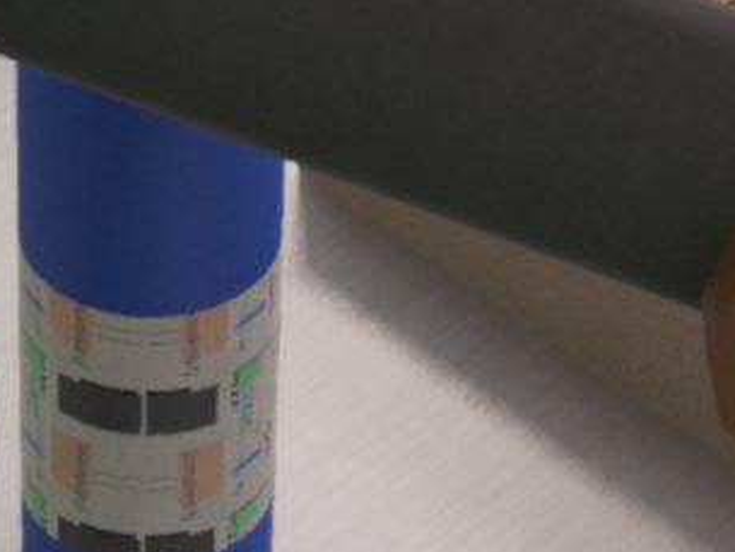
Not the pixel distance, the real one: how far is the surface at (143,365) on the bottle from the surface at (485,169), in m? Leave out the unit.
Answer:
0.36
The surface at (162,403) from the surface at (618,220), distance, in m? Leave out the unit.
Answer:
0.37
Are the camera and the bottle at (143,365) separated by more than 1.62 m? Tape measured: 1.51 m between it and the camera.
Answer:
No.
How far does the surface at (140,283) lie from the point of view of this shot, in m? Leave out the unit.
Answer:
1.49
